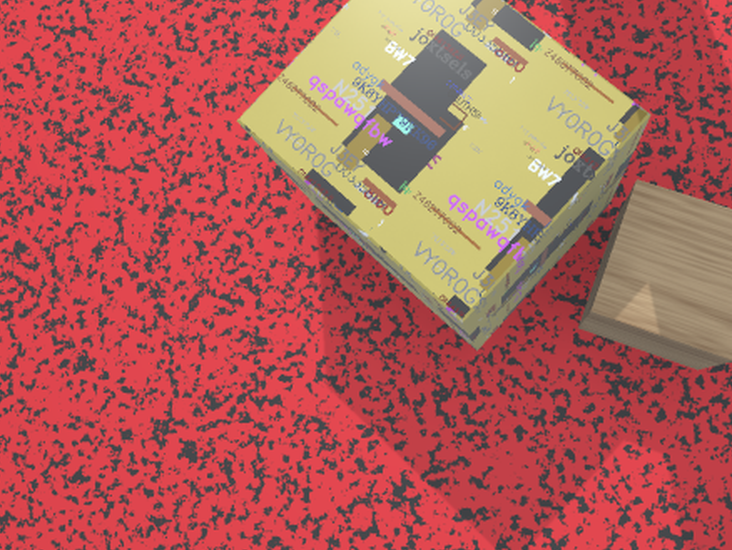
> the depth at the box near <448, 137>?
About 21.4 centimeters.
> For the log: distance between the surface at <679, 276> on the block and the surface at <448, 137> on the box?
About 9.2 centimeters.
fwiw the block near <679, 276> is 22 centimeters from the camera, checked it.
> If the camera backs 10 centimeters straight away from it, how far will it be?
32 centimeters.
